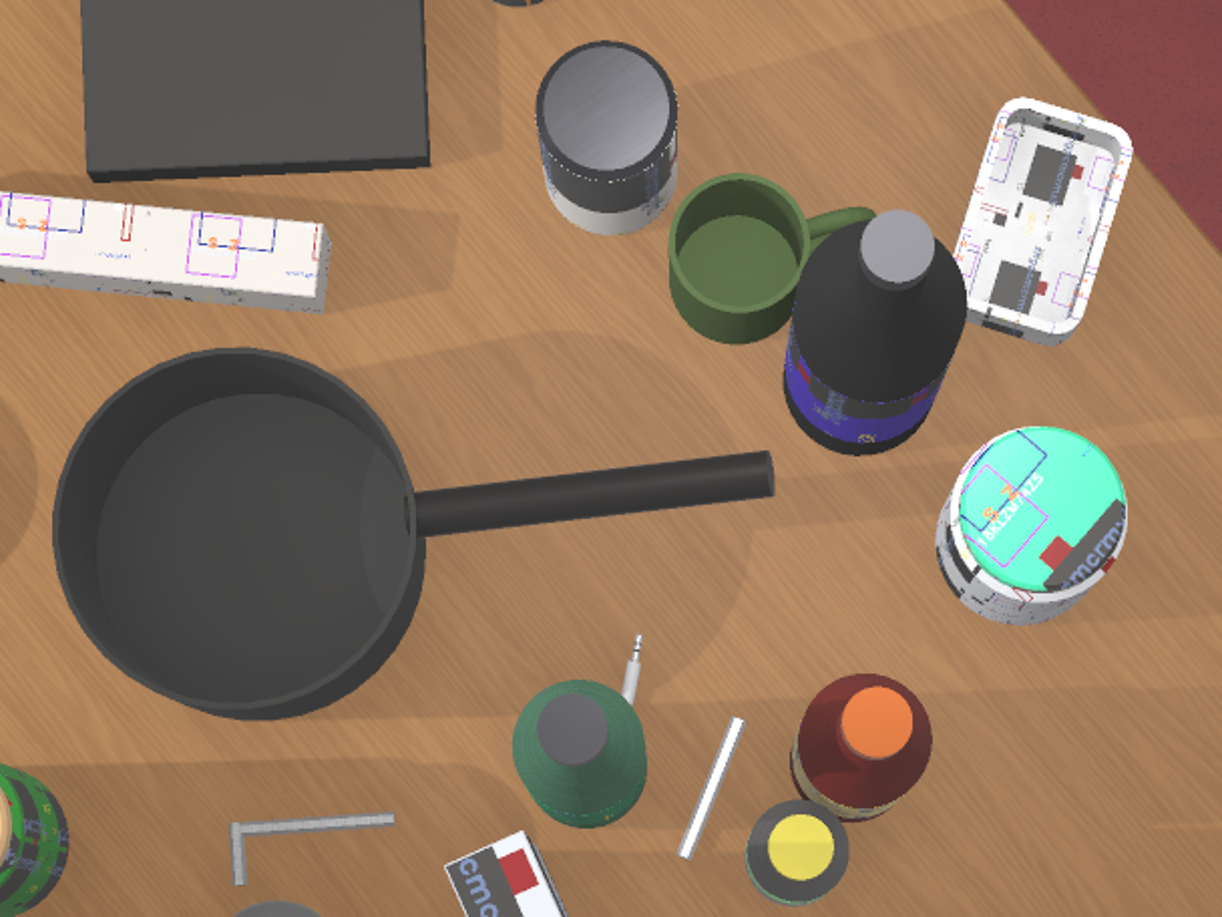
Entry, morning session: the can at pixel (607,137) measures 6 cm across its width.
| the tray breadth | 7 cm |
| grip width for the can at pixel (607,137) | 6 cm |
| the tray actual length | 11 cm |
